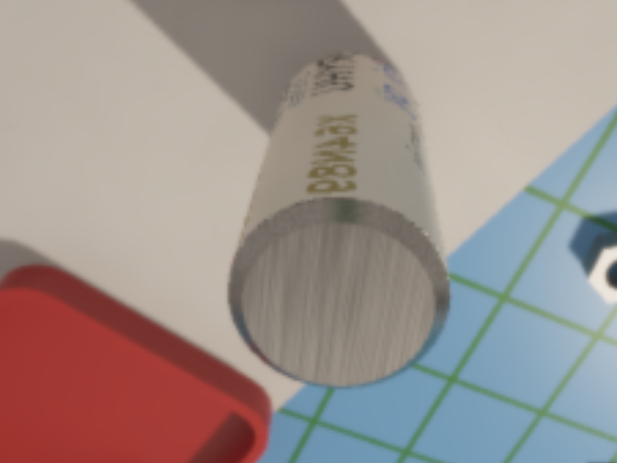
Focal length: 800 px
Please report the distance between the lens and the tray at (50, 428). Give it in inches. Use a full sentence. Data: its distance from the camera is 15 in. The camera depth at the tray at (50, 428) is 15 in.
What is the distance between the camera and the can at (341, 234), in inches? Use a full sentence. The can at (341, 234) has a depth from the camera of 7 in.
